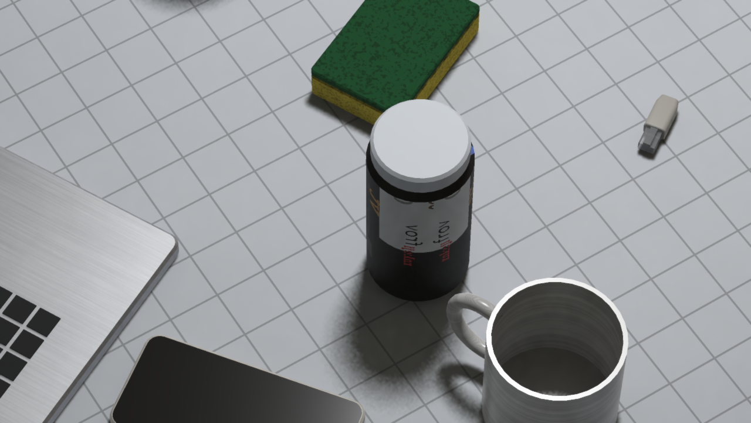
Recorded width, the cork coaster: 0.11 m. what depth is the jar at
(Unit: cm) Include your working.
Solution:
Actual span ≈ 6.7 cm
Opposite edges: (366, 200), (472, 200)
Span in the image = 472 − 366 = 106 px
Focal length ≈ 2750 px
Distance = focal length × actual span ÷ span in the image = 2750 × 6.7 ÷ 106 = 173.8 cm
